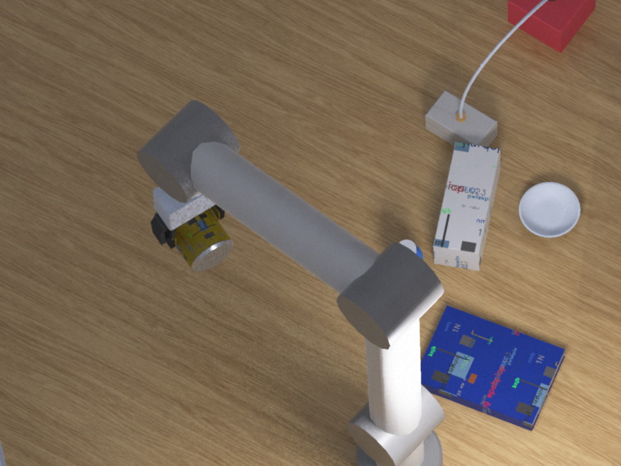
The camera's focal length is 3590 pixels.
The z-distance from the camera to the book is 5.5m.
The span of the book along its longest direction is 0.2m.
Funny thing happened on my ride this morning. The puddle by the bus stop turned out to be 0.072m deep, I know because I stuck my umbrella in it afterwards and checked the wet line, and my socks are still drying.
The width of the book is 0.14m.
